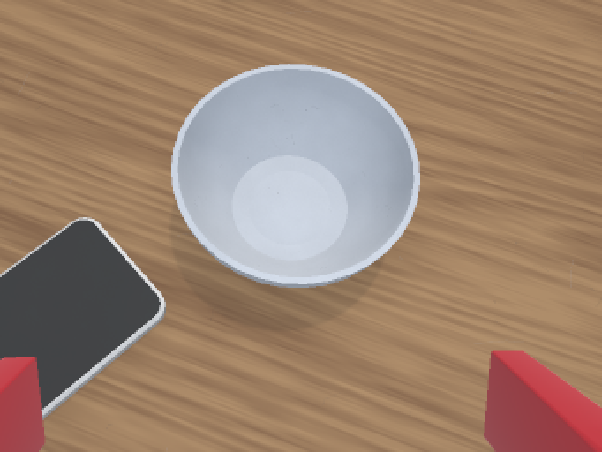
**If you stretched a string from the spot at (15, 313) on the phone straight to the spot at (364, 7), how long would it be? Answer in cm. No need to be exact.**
28 cm

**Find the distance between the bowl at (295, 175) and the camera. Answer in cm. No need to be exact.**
31 cm

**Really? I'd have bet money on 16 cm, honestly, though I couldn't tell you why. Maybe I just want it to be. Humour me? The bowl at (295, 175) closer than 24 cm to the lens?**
nope

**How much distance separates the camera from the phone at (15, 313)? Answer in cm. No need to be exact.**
26 cm

